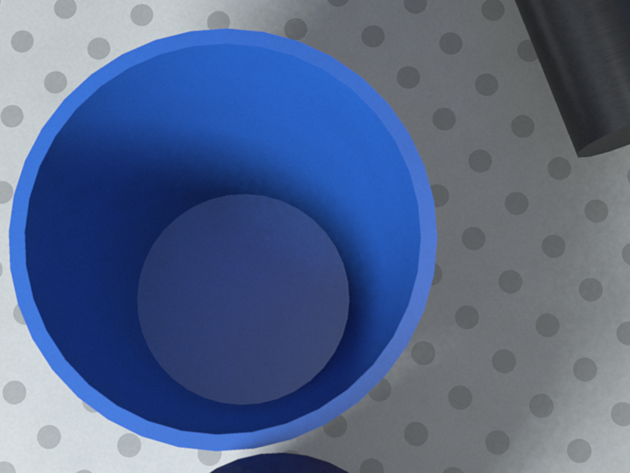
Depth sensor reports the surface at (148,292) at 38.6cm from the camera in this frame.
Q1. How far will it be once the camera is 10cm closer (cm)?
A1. 28.6cm

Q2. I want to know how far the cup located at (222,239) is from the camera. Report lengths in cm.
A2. 38.8cm

